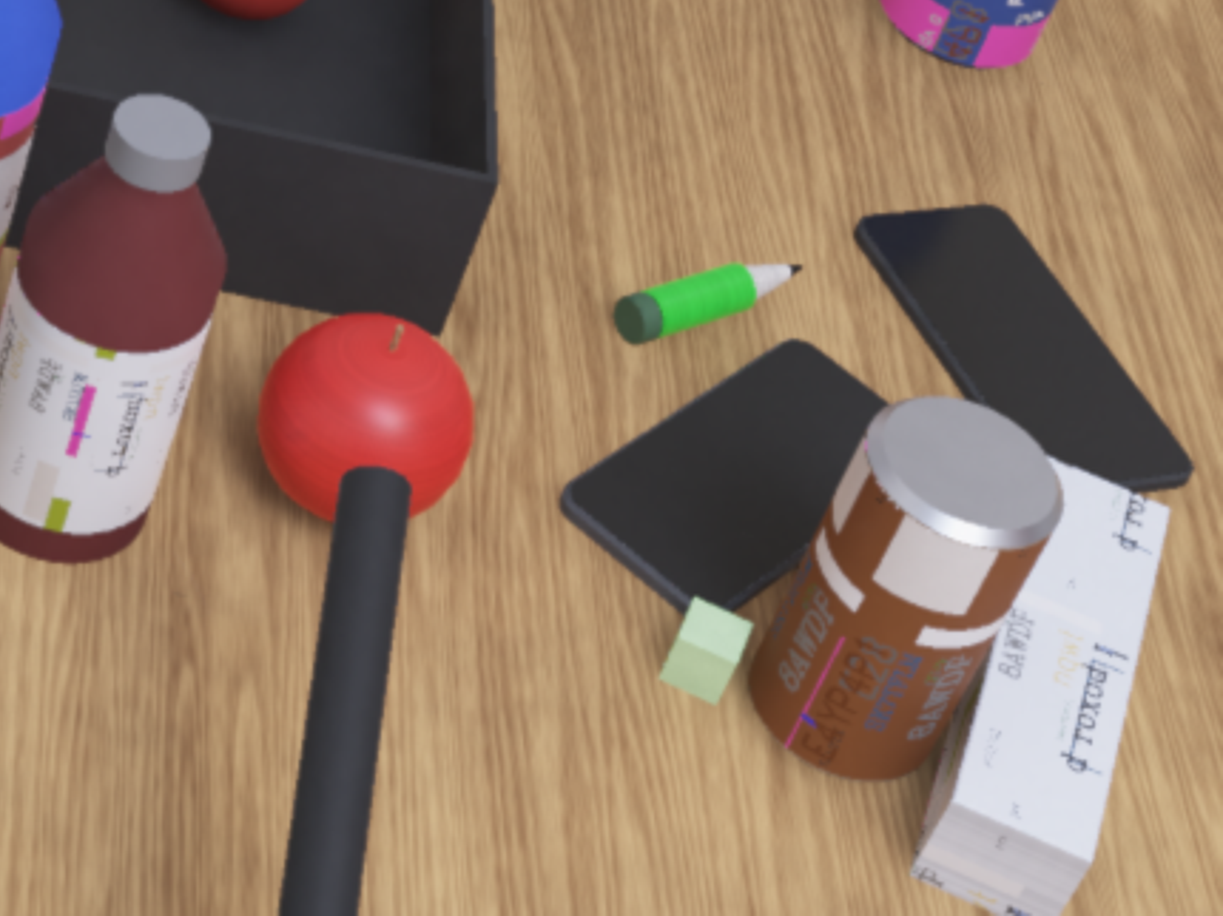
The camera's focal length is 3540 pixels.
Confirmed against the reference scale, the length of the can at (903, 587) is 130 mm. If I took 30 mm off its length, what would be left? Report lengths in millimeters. 100 mm
